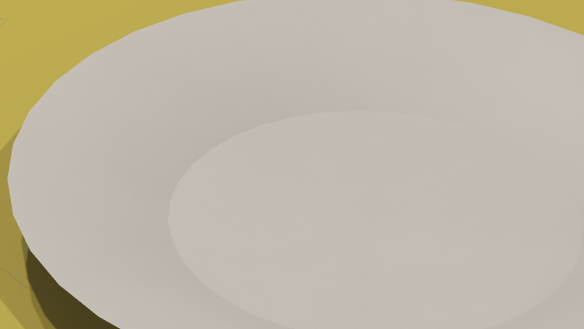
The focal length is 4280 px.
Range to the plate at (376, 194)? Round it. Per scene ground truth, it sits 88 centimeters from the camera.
88 centimeters

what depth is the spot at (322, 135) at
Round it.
90 centimeters

